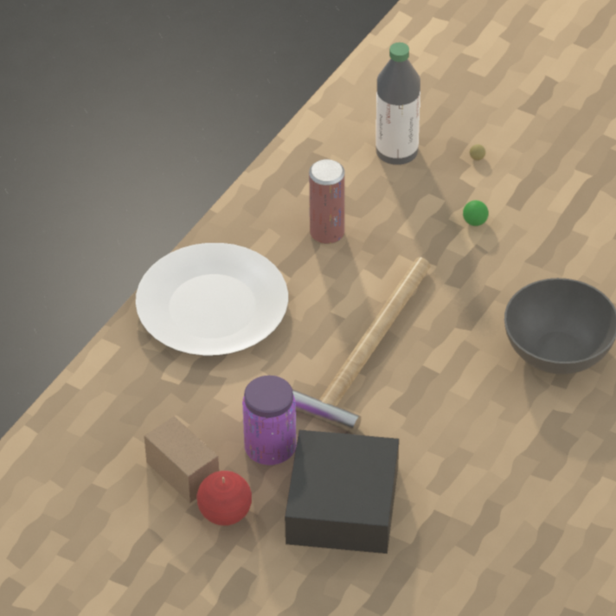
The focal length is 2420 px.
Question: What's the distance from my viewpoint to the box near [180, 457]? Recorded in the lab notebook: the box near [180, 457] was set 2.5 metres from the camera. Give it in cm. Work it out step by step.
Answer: Depth = 250.0 cm (your figure)
Answer: 250.0 cm
